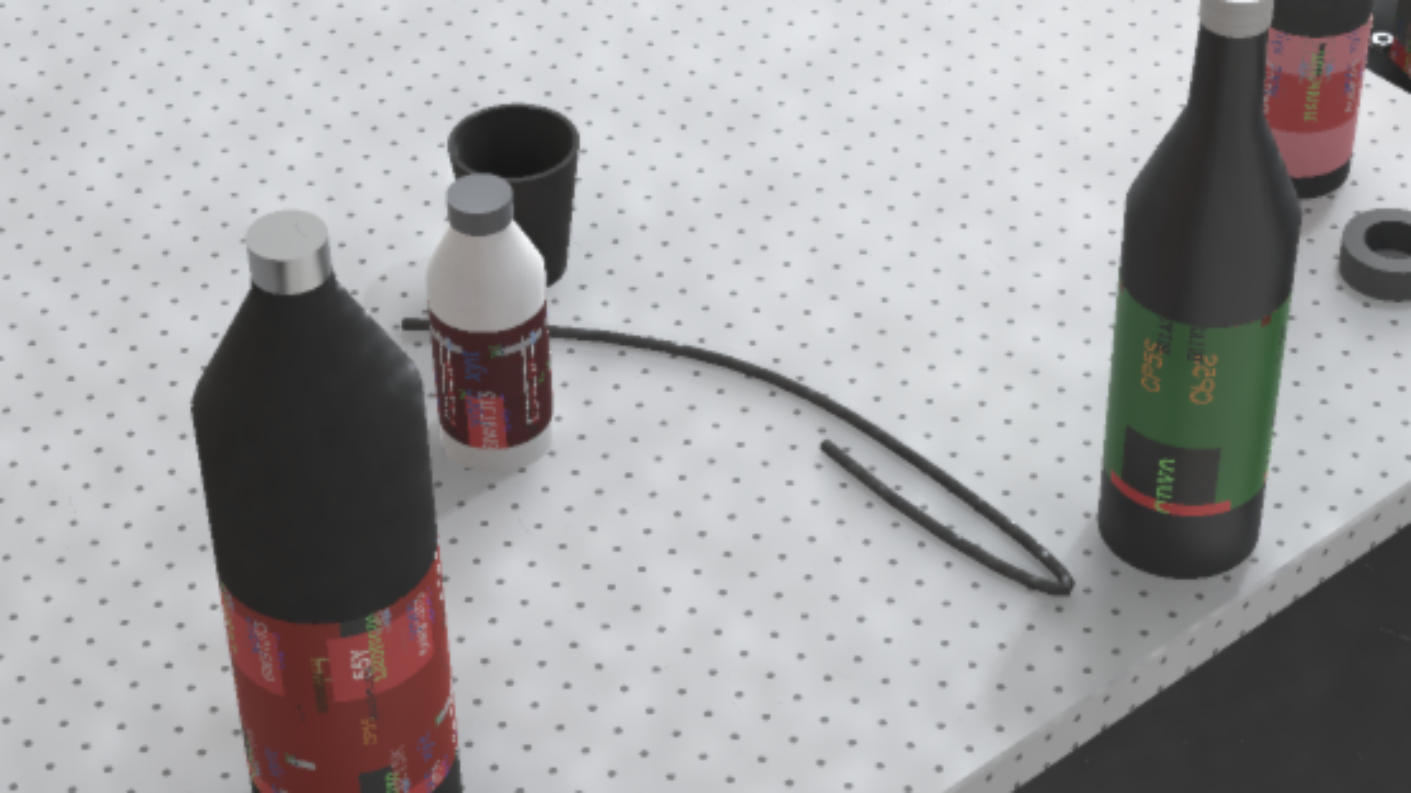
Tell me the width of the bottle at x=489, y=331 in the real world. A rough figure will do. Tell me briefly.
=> Measured across, the bottle at x=489, y=331 comes to 5 cm.
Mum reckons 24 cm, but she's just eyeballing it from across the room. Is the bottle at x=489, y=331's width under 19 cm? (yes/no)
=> Yes.
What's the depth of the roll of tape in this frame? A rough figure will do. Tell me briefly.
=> Relative to the camera, the roll of tape sits at a depth of 167 cm.
